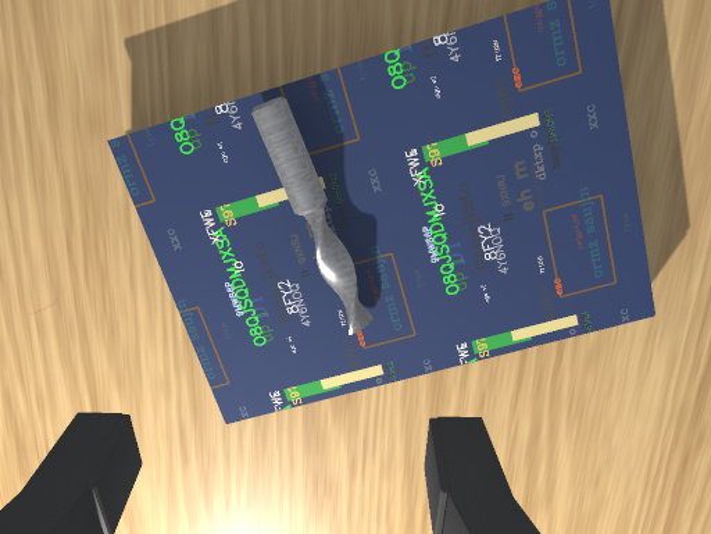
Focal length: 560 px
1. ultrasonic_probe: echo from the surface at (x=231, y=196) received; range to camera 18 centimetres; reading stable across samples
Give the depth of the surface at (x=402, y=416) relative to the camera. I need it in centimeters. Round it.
22 centimetres
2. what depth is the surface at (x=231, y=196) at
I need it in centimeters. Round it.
18 centimetres
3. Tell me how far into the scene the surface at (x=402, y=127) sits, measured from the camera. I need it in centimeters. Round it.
17 centimetres
